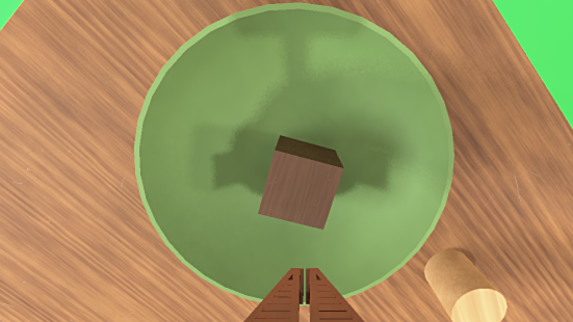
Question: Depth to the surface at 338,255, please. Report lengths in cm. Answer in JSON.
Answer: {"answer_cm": 21}

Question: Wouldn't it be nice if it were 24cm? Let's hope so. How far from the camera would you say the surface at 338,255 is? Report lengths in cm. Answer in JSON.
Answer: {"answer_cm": 21}

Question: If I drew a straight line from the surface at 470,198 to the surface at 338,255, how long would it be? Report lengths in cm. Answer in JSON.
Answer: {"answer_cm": 12}

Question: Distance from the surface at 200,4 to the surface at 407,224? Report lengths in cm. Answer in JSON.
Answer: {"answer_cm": 21}

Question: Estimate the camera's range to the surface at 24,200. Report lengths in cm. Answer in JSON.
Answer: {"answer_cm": 24}

